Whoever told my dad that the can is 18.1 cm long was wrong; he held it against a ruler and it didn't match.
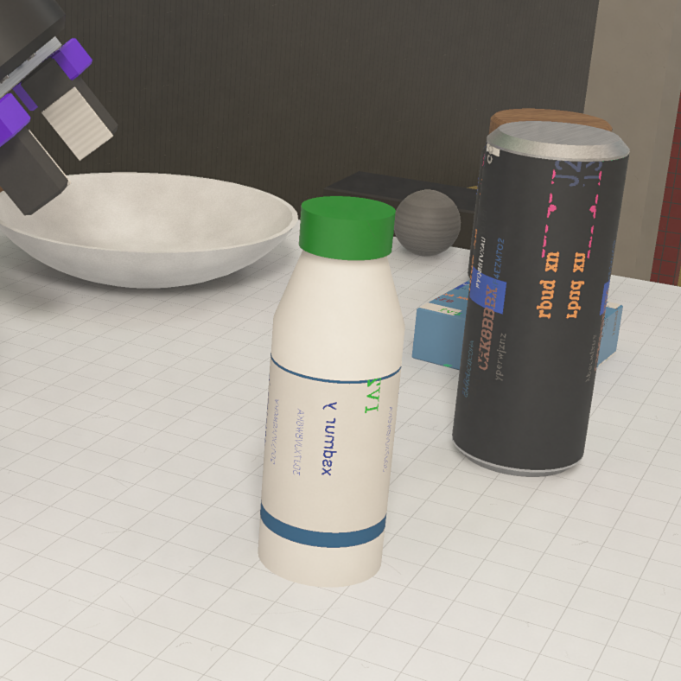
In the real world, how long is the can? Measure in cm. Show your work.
Depth ≈ 54.6 cm
Edges: (518, 476), (560, 123)
Size in the image = sqrt((560 - 518)^2 + (476 - 123)^2) = 355 px
Focal length ≈ 1400 px
Actual size = depth * size in the image / focal length = 54.6 * 355 / 1400 = 13.8 cm
